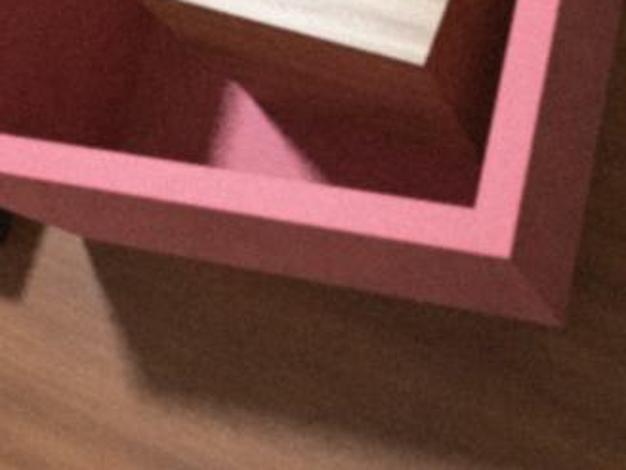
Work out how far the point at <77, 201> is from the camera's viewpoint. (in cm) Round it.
16 cm, roughly.
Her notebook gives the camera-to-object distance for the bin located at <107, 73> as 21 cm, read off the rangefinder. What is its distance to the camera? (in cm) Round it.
From what you told me, 21 cm.
